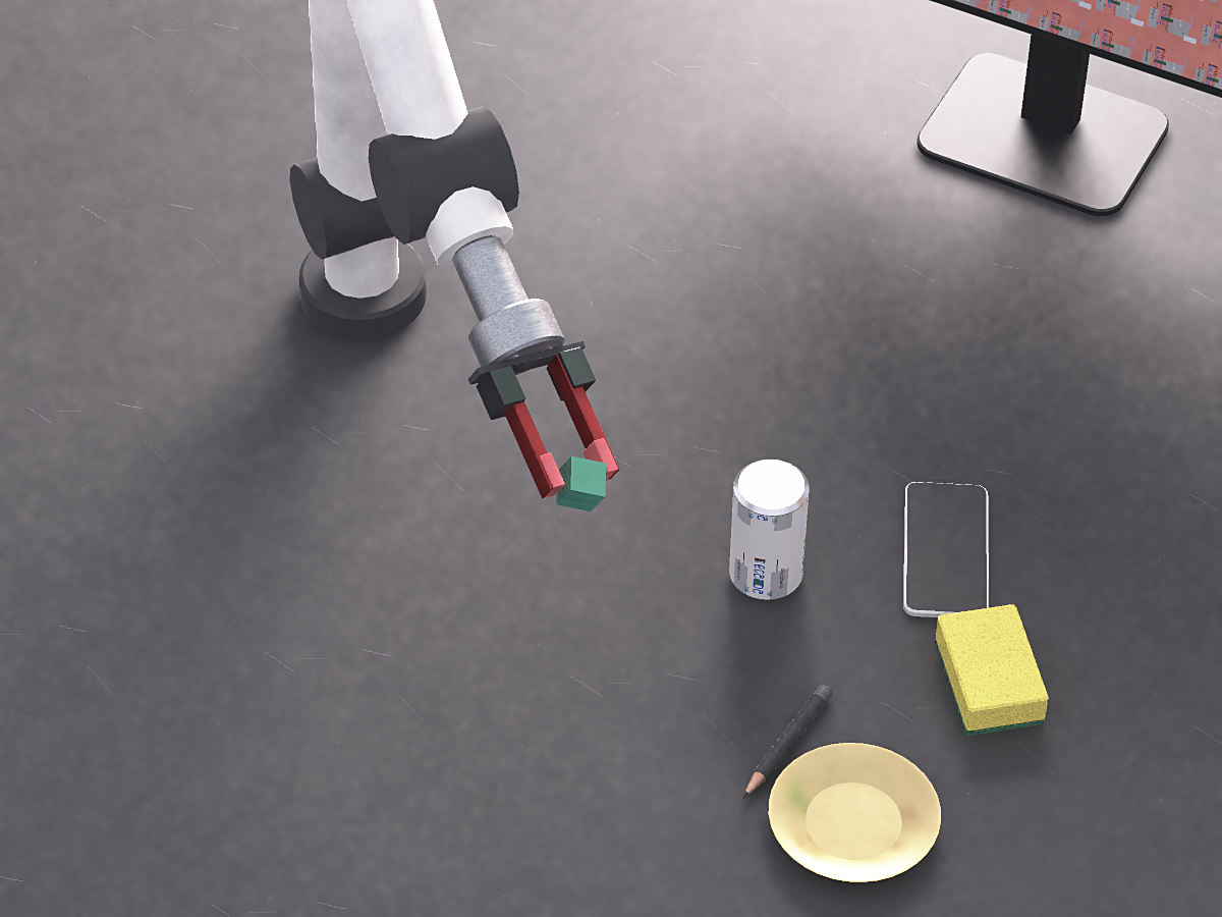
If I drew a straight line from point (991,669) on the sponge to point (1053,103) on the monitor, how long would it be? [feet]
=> The distance is about 2.4ft.
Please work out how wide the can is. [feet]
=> About 0.2ft.
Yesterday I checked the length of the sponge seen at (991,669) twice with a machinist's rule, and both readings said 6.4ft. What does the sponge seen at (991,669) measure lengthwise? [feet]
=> I think there's been a mix-up: it looks like 0.4ft, not 6.4ft.
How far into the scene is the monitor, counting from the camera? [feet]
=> About 11.7ft from the camera.
